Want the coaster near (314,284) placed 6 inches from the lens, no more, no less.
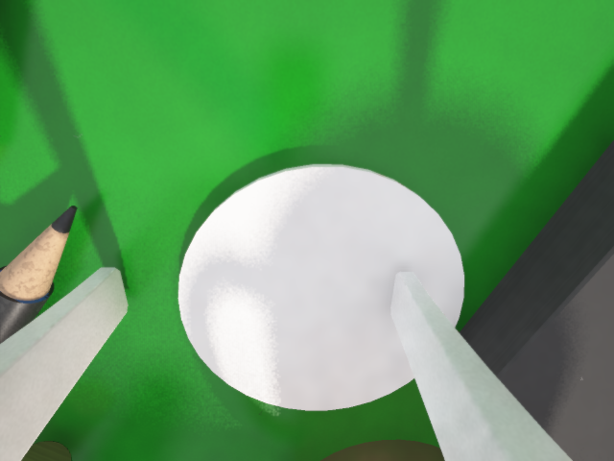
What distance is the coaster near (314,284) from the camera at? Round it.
4 inches
